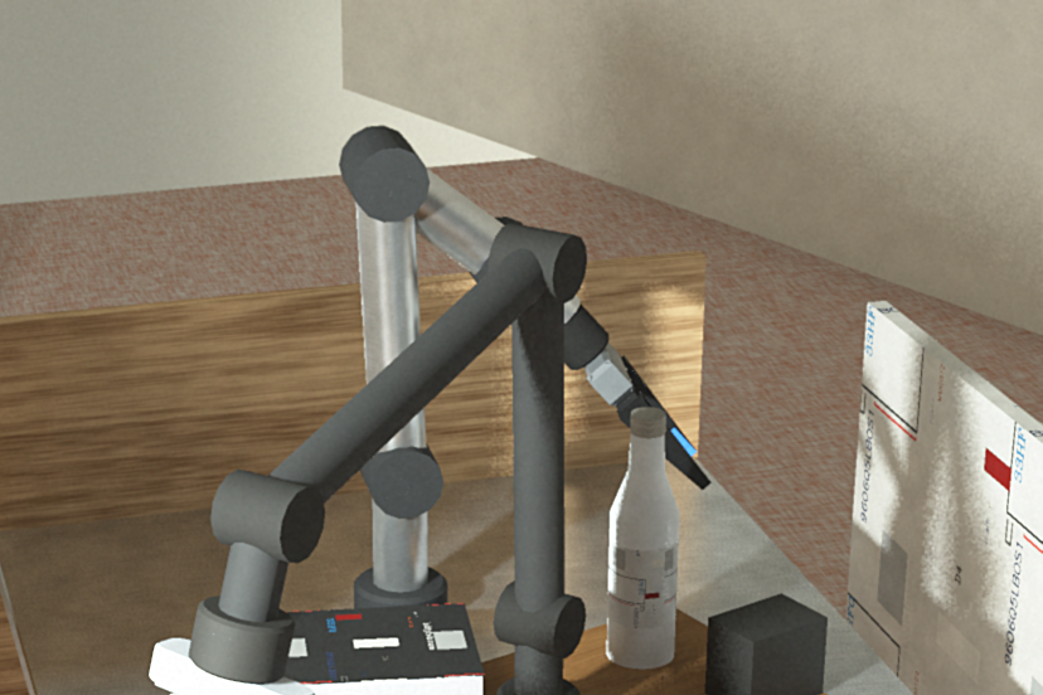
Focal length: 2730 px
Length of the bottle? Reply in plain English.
0.24 meters or so.
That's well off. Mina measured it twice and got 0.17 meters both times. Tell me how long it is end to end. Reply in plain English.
0.17 meters, going by the figure you gave.
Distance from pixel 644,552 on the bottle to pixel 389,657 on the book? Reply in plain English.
Straight line: 0.17 meters.
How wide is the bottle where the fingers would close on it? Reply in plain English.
0.04 meters
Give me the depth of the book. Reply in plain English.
1.7 meters from the camera.
